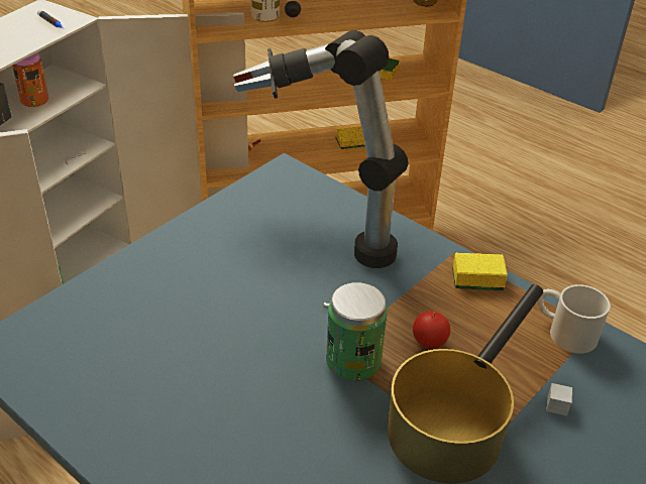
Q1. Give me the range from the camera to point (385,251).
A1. 1.52 meters.

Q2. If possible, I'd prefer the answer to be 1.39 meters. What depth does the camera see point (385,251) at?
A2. 1.52 meters.

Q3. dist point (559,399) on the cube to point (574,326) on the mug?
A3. 0.14 meters.

